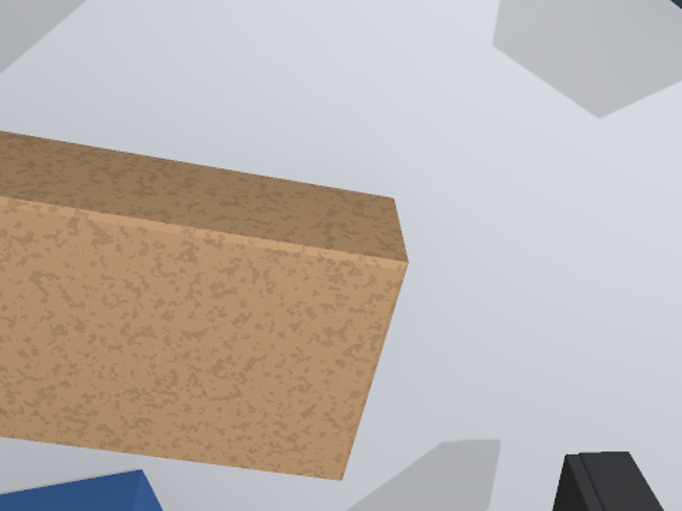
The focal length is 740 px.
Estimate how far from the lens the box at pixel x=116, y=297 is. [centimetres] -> Close to 9.5 cm.
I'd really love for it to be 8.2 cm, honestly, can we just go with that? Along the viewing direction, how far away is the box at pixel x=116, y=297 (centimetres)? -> Its depth is about 9.5 cm.
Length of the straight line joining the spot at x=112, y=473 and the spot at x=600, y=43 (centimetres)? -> About 11.1 cm apart.
